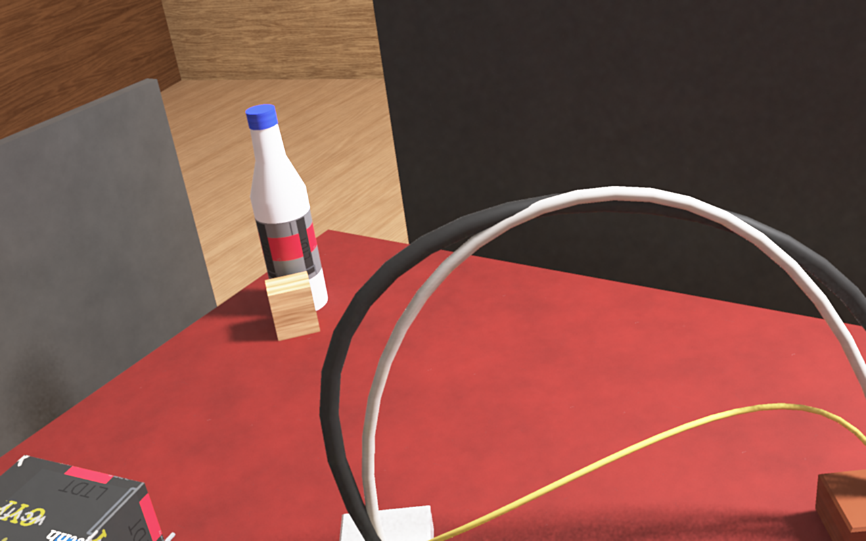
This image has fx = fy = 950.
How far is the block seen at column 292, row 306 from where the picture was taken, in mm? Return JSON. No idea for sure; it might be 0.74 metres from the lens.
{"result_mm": 999}
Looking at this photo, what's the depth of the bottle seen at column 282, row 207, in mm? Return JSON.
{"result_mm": 995}
